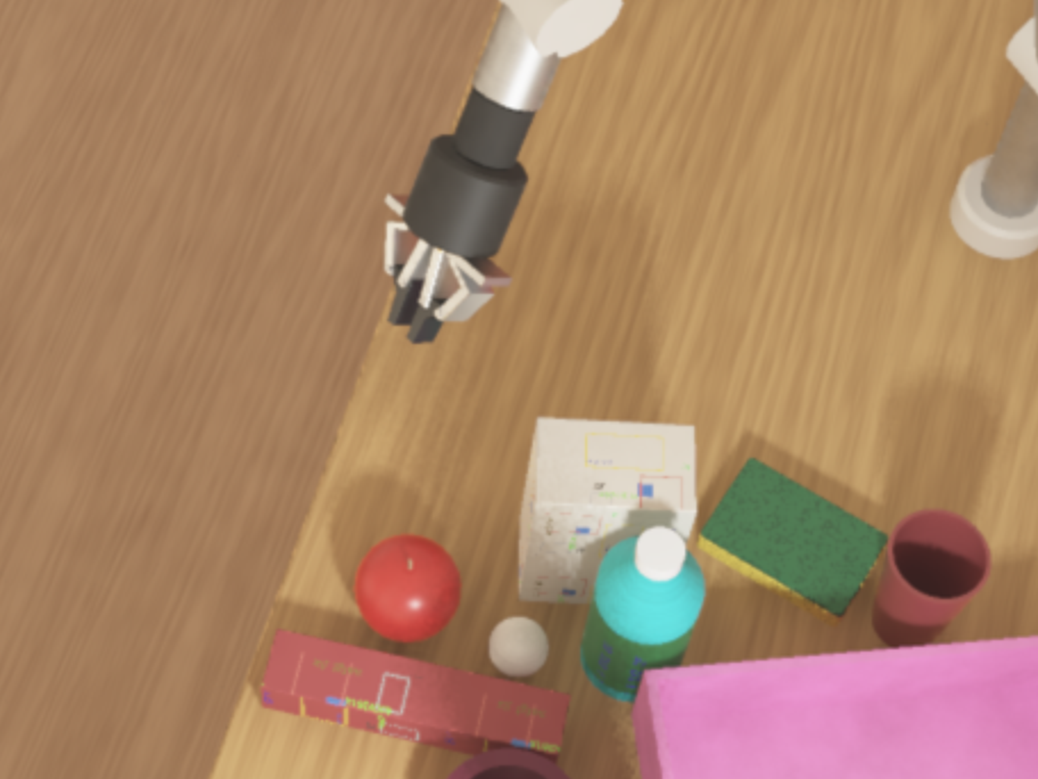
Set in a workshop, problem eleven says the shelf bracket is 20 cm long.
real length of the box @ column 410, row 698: 20 cm
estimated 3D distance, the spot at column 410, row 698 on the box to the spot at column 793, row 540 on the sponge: 29 cm
